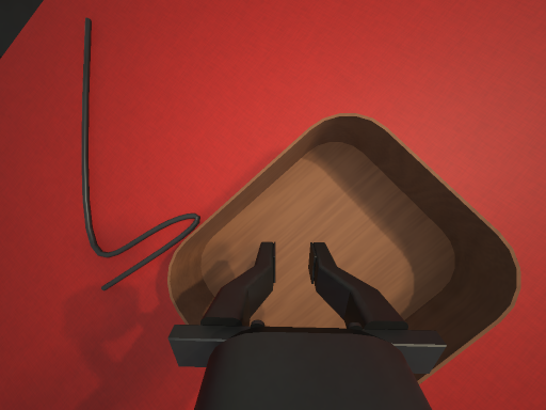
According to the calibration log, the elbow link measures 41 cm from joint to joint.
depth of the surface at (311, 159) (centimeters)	18.7
